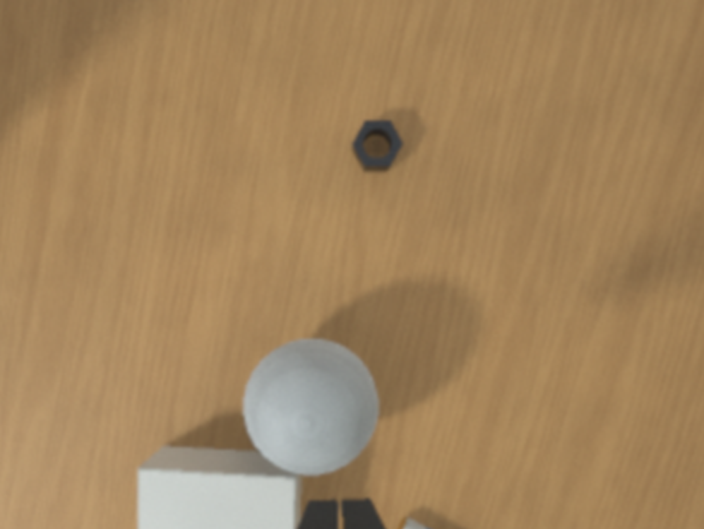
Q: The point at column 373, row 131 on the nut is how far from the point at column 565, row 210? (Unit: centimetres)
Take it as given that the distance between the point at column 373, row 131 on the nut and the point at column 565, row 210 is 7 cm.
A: 7 cm
